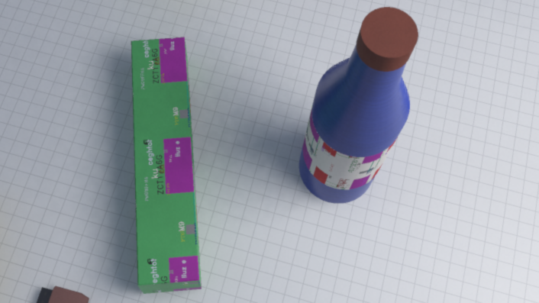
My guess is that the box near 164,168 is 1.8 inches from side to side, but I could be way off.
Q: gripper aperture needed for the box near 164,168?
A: ~1.7 inches.
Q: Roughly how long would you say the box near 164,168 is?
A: ~7.7 inches.
